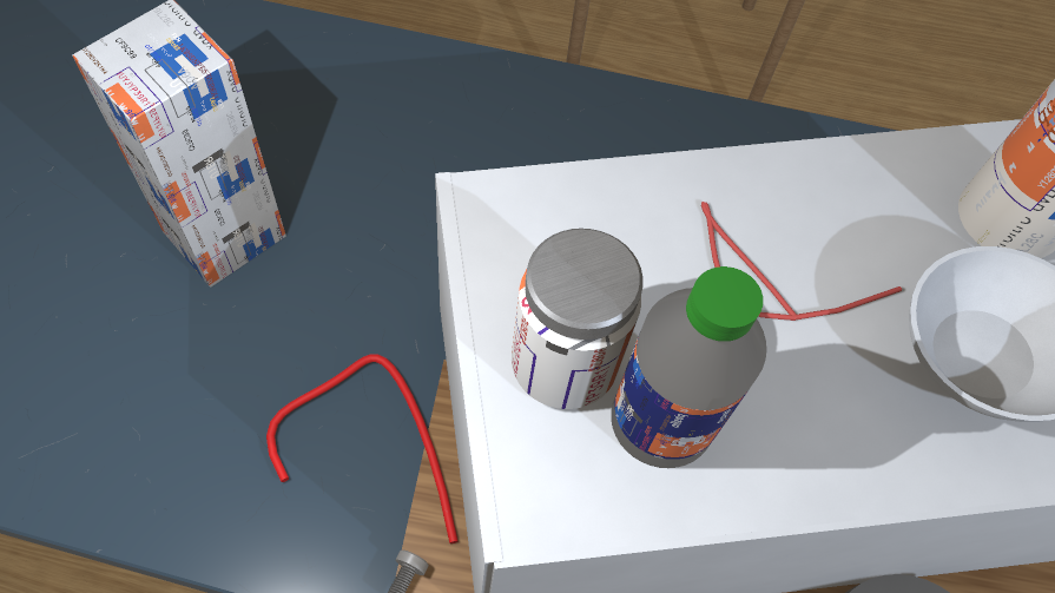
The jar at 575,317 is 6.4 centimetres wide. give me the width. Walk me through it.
Actual size = 6.4 cm (your figure)
No estimate is needed, so the answer is 6.4 cm.
